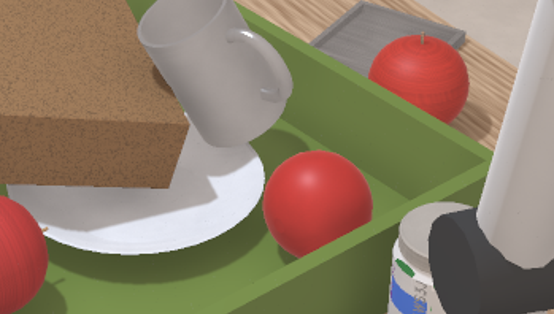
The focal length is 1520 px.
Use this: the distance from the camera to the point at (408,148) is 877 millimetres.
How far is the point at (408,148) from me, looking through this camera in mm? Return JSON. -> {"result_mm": 877}
